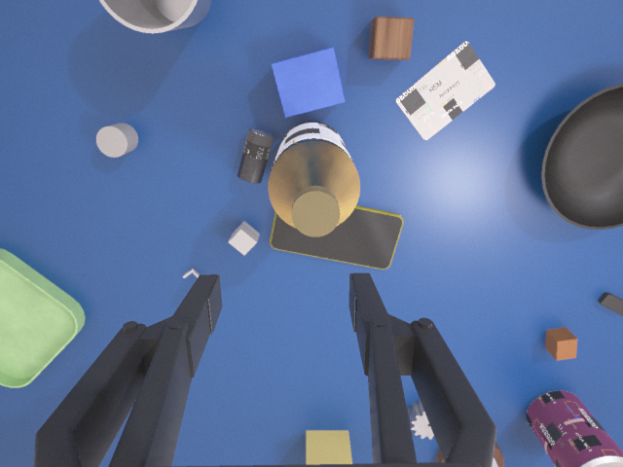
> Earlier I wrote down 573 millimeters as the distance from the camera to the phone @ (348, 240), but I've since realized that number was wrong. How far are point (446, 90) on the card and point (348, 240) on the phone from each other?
Between point (446, 90) on the card and point (348, 240) on the phone, the distance is 185 millimeters.
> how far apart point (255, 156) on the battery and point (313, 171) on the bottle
Between point (255, 156) on the battery and point (313, 171) on the bottle, the distance is 151 millimeters.
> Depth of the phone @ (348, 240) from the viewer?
Measured from the camera, the phone @ (348, 240) is 470 millimeters away.
